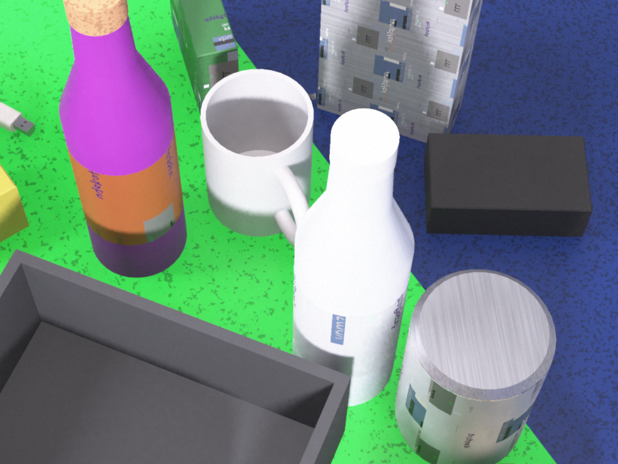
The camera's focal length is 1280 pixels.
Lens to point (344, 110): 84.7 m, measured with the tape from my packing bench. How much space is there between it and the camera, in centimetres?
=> Roughly 84.7 cm. The 84.7 m figure must have the wrong number or unit.
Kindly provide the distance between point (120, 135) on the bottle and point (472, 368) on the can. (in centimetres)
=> Around 21.6 cm, point to point.
